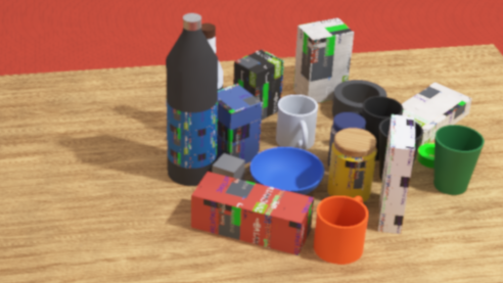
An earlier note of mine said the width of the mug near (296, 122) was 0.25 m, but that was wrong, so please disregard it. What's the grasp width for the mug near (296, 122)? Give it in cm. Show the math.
Depth ≈ 176.5 cm
Endpoints: (278, 120), (315, 123)
Size in the image = sqrt((315 - 278)^2 + (123 - 120)^2) = 37 px
Focal length ≈ 950 px
Actual size = depth * size in the image / focal length = 176.5 * 37 / 950 = 6.9 cm
